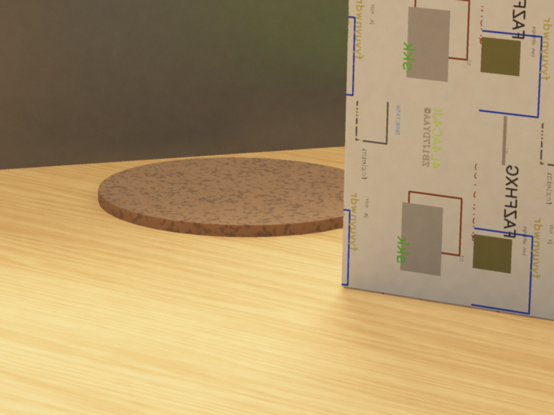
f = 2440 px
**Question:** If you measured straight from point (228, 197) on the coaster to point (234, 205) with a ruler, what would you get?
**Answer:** around 12 millimeters

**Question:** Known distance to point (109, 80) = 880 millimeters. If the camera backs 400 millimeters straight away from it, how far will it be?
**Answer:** 1280 millimeters

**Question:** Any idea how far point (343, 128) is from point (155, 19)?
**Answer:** around 87 millimeters

